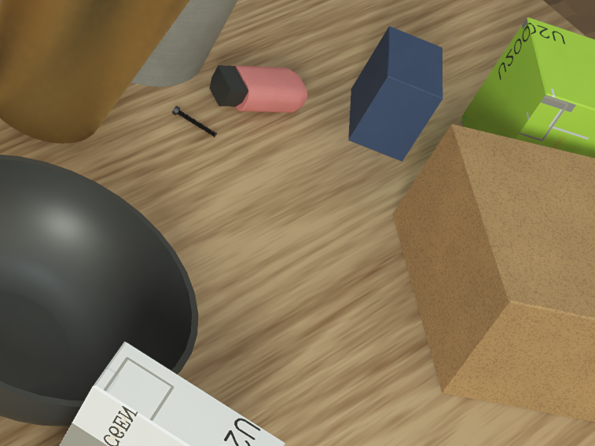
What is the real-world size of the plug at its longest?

Maybe 5.2 cm.

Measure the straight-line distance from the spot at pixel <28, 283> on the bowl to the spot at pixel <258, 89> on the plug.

approx 20.9 cm

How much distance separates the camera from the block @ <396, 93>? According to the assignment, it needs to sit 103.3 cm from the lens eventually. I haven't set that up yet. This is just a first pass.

Somewhere near 101.4 cm.

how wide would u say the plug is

The plug: about 2.4 cm.

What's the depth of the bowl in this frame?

I'd estimate 85.9 cm.

